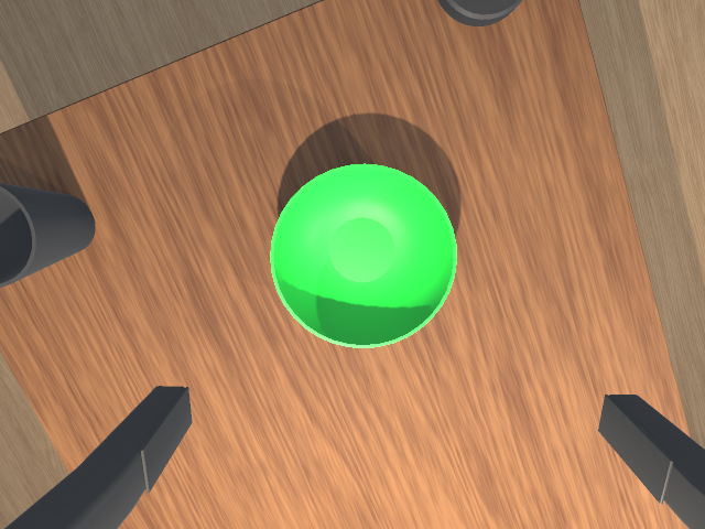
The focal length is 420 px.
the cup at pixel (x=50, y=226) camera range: 0.354 m
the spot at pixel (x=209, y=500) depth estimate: 0.492 m
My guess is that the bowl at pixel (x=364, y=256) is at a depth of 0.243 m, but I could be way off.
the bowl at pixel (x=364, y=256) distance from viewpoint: 0.436 m
